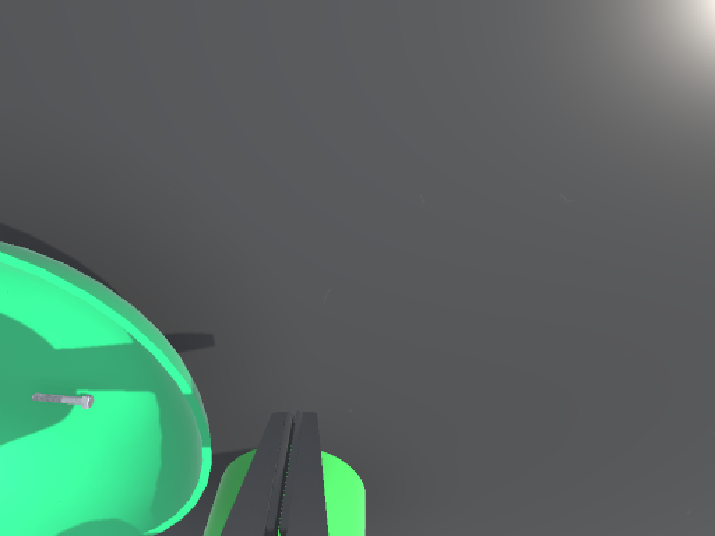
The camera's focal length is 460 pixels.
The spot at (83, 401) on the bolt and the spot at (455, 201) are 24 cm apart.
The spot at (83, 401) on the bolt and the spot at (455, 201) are 24 cm apart.
